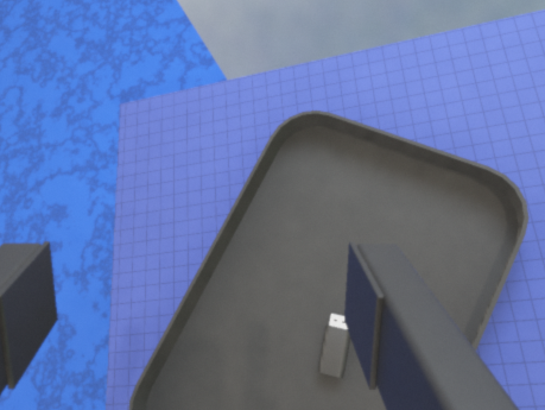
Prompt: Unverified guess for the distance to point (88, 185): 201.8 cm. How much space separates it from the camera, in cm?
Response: 161.5 cm

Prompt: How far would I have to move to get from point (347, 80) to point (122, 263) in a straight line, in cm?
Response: 26.1 cm

